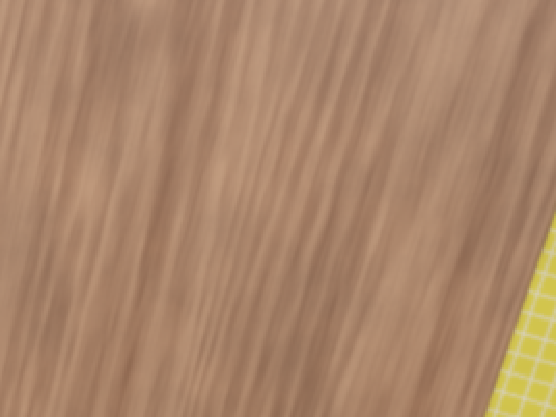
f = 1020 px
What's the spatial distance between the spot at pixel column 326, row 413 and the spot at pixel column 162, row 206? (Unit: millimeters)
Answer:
97 mm
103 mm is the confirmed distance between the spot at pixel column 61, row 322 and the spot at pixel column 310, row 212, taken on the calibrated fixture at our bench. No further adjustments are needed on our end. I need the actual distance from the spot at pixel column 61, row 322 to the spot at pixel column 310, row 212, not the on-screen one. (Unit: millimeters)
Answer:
103 mm
